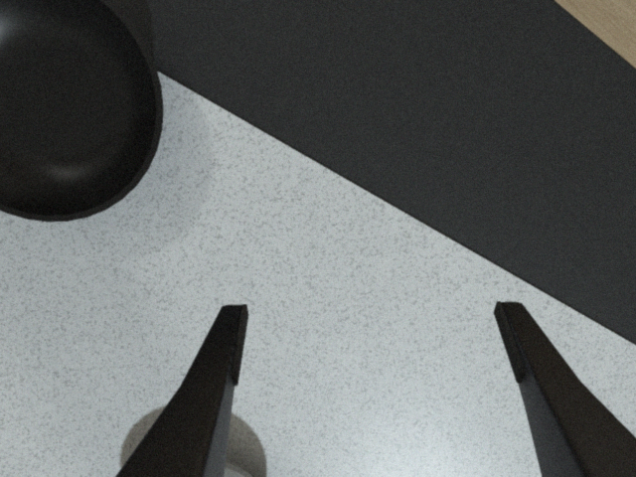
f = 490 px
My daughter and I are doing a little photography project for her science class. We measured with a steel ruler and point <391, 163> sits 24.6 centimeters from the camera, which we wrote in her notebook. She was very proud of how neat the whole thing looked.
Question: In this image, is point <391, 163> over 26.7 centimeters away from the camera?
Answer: nope

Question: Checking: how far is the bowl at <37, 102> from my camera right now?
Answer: Depth: 23.3 centimeters.

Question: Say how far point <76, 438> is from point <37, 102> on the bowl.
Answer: I get 18.3 centimeters.

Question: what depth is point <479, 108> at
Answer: It's 24 centimeters away.

